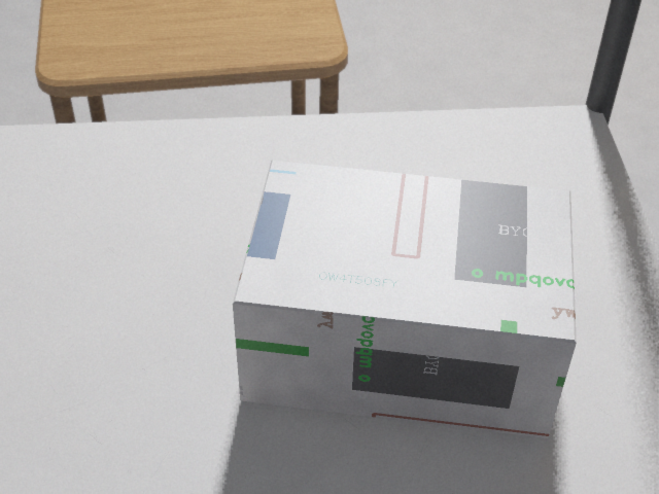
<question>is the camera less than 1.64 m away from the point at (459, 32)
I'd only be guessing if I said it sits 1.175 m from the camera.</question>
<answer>nope</answer>
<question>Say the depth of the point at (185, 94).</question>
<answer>2.13 m</answer>
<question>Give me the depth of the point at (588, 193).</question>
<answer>0.491 m</answer>
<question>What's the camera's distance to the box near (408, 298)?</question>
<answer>0.364 m</answer>
